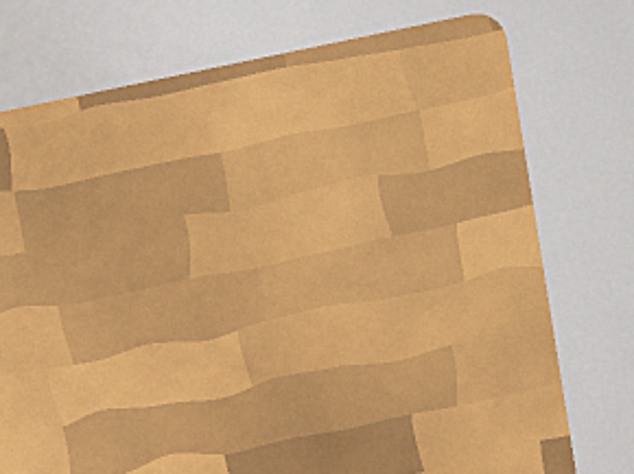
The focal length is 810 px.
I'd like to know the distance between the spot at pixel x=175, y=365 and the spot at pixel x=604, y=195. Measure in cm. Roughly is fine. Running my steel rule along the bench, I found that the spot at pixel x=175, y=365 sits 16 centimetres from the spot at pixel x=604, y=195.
16 centimetres
